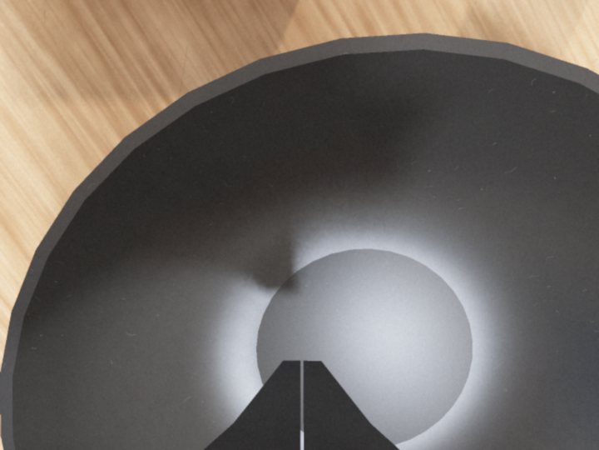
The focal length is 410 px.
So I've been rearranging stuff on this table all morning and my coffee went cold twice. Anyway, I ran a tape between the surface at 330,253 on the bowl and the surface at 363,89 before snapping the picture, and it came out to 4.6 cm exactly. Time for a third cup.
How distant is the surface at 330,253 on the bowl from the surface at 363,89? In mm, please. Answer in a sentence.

I get 46 mm.

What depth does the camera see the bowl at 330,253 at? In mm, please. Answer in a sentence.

The camera is 105 mm from the bowl at 330,253.

